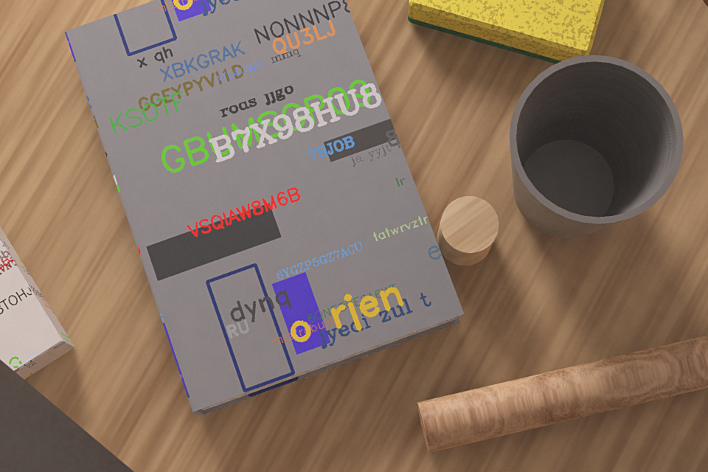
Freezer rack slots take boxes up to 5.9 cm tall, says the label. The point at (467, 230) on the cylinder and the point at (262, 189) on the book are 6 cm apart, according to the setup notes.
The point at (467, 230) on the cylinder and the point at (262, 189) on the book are 6 cm apart.
